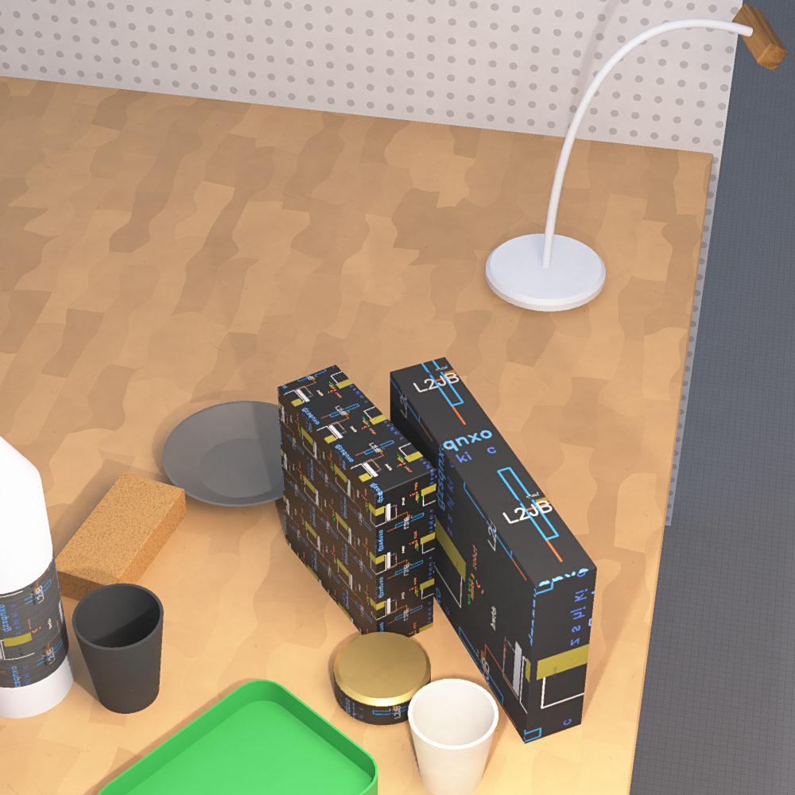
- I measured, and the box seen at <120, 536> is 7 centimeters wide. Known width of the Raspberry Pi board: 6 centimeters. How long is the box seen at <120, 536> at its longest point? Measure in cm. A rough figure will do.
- Along its longest axis, the box seen at <120, 536> measures 14 centimeters.
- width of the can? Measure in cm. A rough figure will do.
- The width across the can works out to 8 centimeters.
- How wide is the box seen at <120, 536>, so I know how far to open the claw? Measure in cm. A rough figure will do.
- Measured across, the box seen at <120, 536> comes to 7 centimeters.
